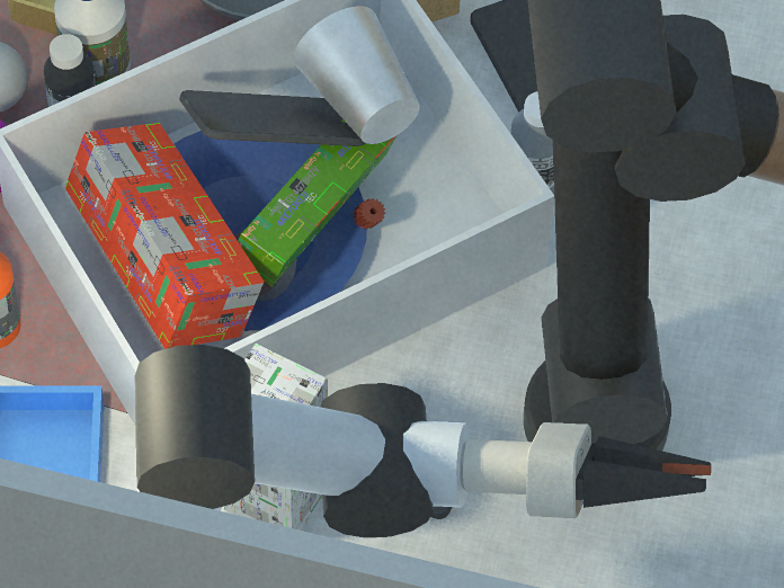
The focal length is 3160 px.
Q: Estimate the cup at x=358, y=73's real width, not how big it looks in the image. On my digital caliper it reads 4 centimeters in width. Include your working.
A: Actual span = 4.0 cm (your figure)
No estimate is needed, so the answer is 4.0 cm.
